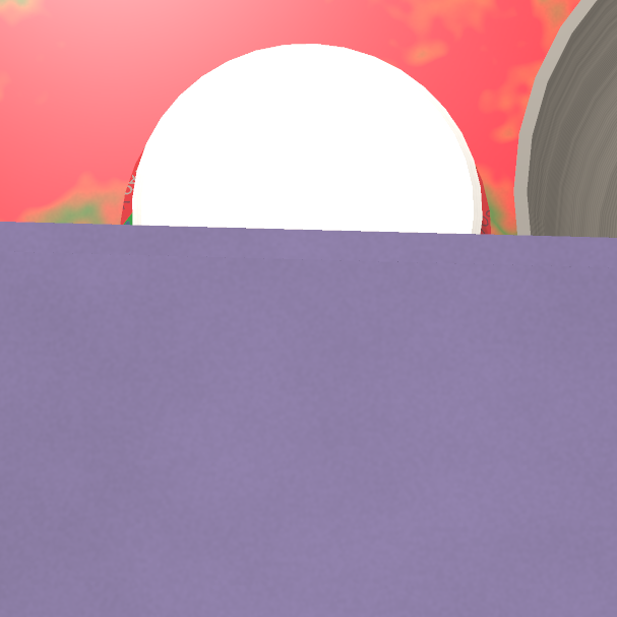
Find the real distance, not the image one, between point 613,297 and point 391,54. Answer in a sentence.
The distance from point 613,297 to point 391,54 is 15.6 inches.
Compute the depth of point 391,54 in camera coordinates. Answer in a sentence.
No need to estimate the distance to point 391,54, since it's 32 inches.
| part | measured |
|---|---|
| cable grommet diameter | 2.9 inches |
The distance from the camera to point 391,54 is 32 inches.
